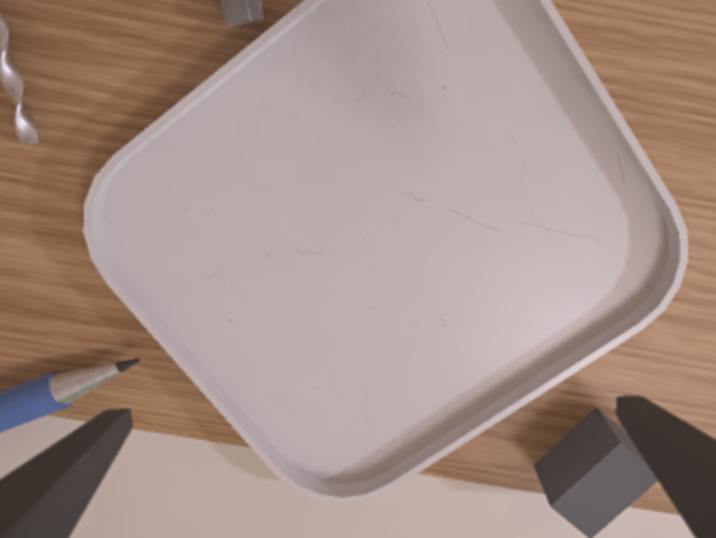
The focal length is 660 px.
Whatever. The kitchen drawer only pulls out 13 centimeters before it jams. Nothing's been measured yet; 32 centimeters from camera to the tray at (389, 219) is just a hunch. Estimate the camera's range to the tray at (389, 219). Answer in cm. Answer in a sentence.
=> The tray at (389, 219) sits 22.8 cm from the camera.
